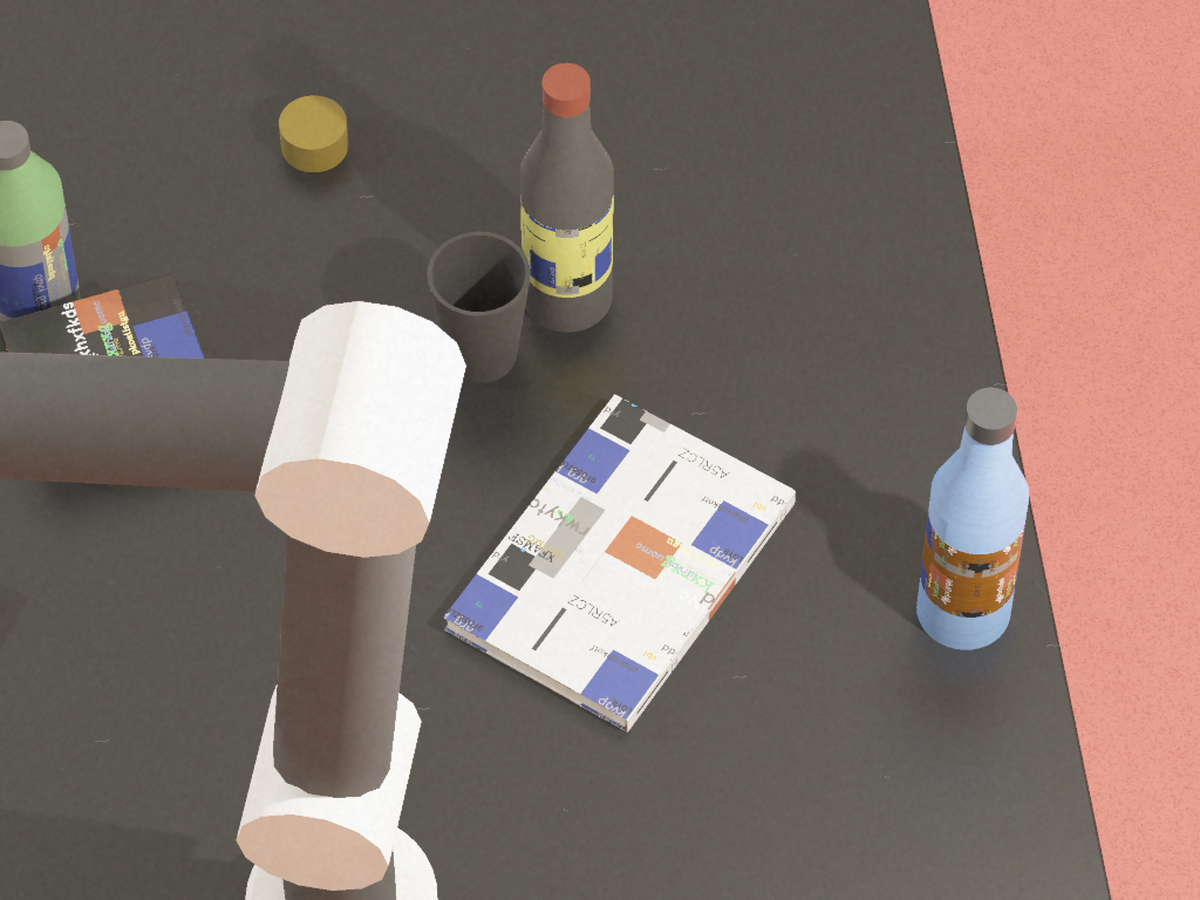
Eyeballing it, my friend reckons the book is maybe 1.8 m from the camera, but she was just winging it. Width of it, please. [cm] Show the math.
Depth ≈ 278.4 cm
Opposite edges: (534, 498), (705, 623)
Apparent span = sqrt((705 - 534)^2 + (623 - 498)^2) = 212 px
Focal length ≈ 4360 px
Actual span = depth * apparent span / focal length = 278.4 * 212 / 4360 = 13.5 cm
